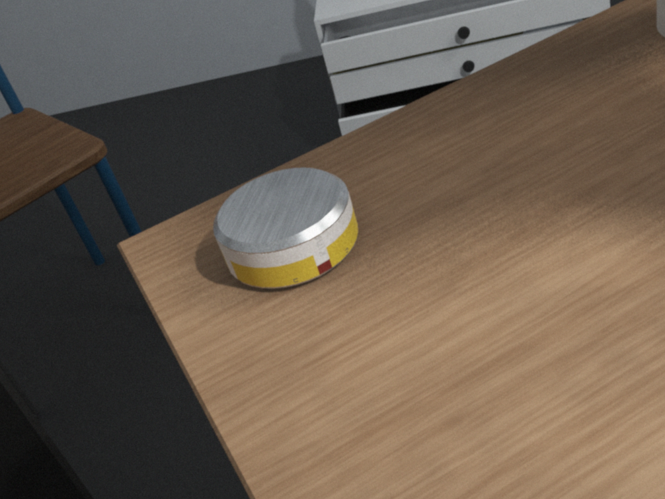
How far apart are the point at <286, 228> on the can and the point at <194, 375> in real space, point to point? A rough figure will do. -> 10 cm
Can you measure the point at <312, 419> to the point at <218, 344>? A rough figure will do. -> 9 cm
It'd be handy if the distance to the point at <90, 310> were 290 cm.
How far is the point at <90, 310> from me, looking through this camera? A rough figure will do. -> 193 cm
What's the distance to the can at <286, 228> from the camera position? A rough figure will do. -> 45 cm
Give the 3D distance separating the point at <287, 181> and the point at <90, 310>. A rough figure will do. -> 156 cm
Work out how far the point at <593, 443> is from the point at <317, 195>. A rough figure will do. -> 22 cm
